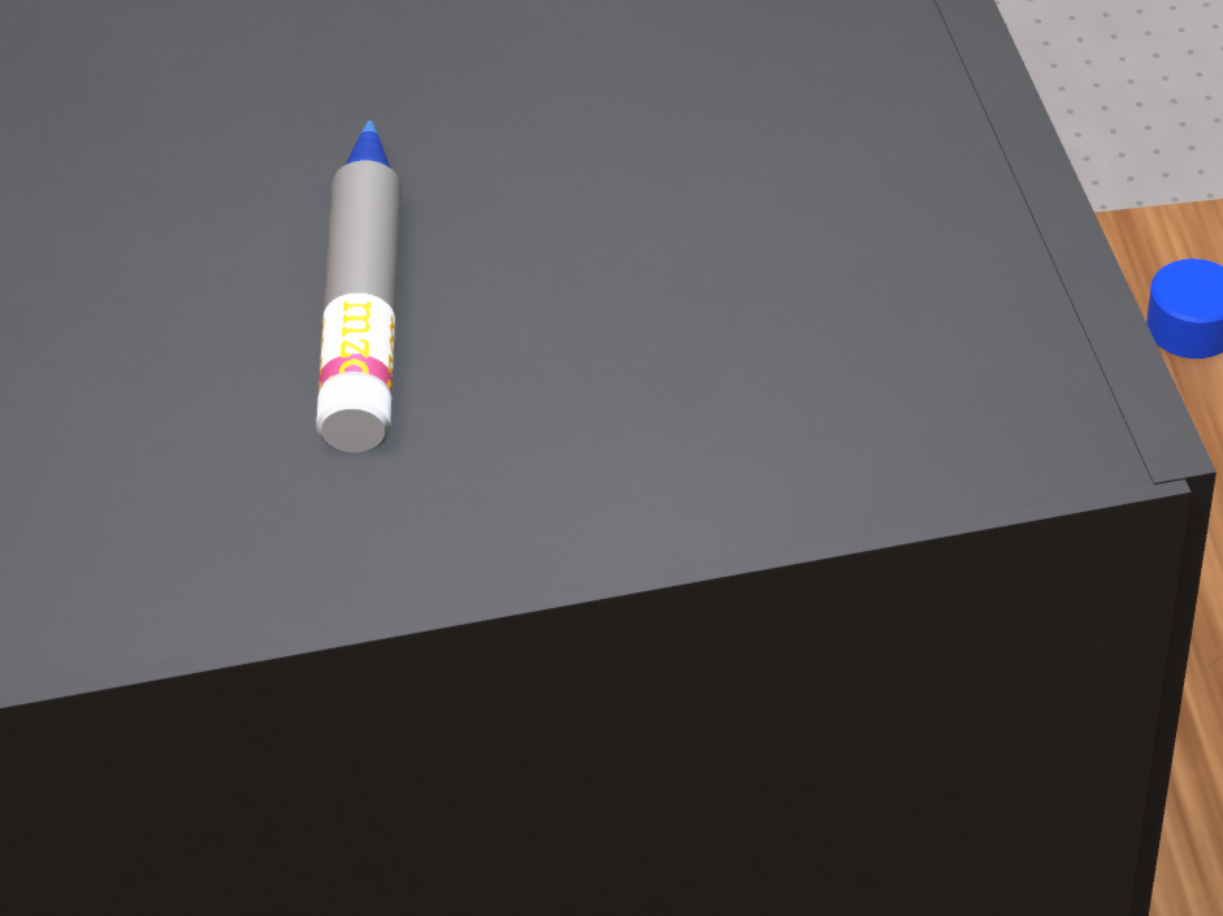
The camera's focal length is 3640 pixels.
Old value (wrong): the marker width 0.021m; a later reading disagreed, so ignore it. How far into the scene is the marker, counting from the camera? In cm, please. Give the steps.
True size ≈ 1.4 cm
Edges: (325, 284), (395, 288)
Apparent size = √((395 - 325)² + (288 - 284)²) = 70 px
Depth = focal length · true size / apparent size = 3640 · 1.4 / 70 = 72.8 cm
